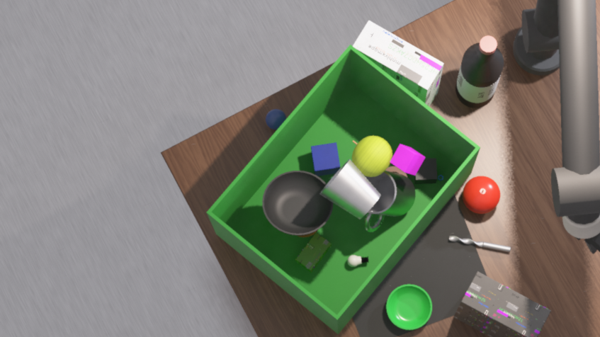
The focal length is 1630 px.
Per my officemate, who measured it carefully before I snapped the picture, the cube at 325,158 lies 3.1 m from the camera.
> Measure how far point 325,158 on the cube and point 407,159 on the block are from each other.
0.2 m
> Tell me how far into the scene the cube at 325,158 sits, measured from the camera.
3.1 m
